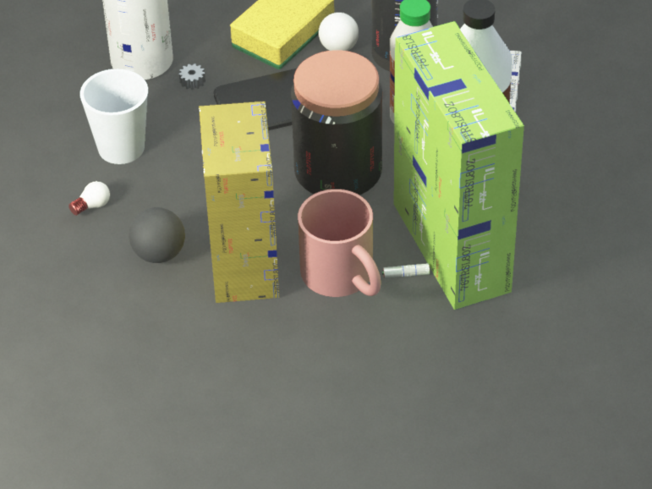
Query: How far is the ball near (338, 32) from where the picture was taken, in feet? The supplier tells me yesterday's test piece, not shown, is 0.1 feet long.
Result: 6.9
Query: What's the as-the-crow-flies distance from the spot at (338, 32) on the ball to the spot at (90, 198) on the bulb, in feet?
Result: 1.1
